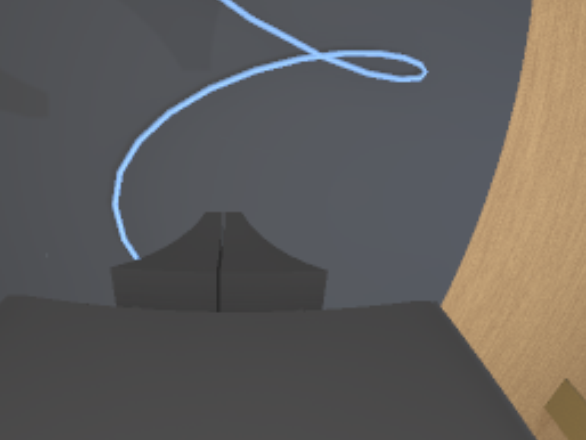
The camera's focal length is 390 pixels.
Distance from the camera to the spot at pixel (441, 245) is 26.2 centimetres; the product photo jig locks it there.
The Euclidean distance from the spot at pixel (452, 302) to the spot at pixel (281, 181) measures 146.2 centimetres.
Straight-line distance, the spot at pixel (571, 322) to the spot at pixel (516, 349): 41.3 centimetres.
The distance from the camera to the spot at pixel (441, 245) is 26.2 centimetres.
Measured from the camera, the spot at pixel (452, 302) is 147.5 centimetres away.
